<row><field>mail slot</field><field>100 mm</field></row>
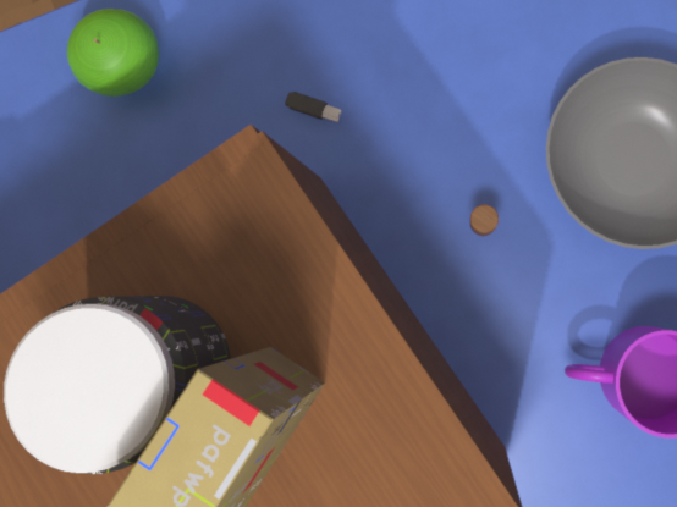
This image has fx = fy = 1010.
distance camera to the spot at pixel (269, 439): 515 mm
